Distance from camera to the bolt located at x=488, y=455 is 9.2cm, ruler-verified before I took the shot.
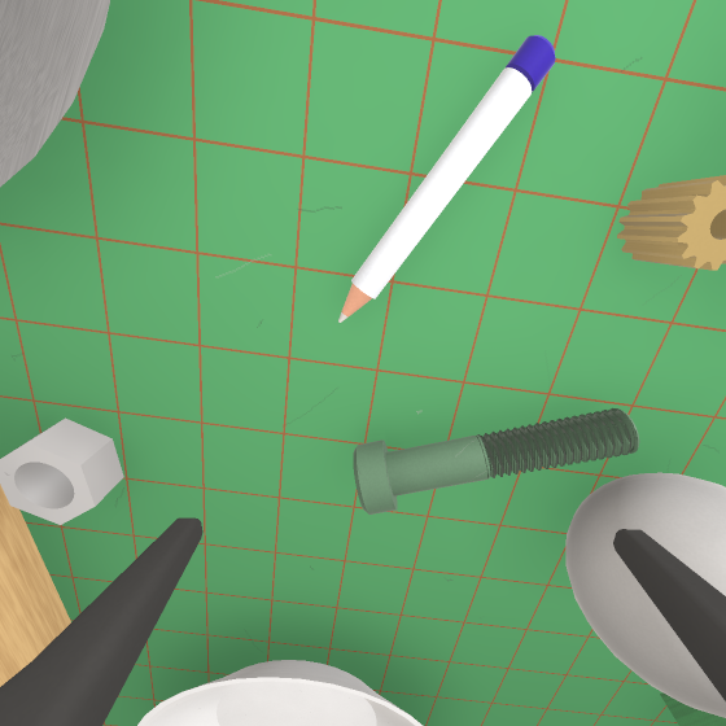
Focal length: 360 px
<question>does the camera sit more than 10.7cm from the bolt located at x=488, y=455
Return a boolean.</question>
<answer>false</answer>
